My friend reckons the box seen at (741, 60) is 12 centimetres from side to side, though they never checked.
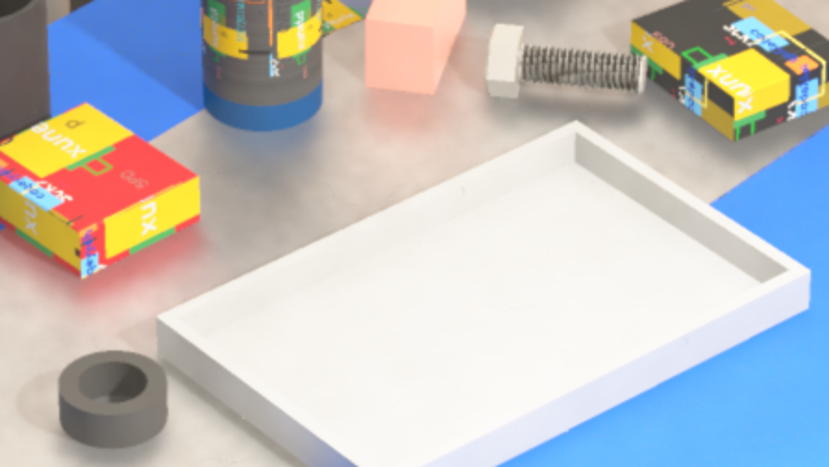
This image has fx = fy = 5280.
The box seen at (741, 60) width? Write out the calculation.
Depth: about 261.8 cm
Endpoints: (668, 6), (809, 111)
Size in pixels = sqrt((809 - 668)^2 + (111 - 6)^2) = 176 px
Physical size = depth * size in pixels / focal length = 261.8 * 176 / 5280 = 8.7 cm
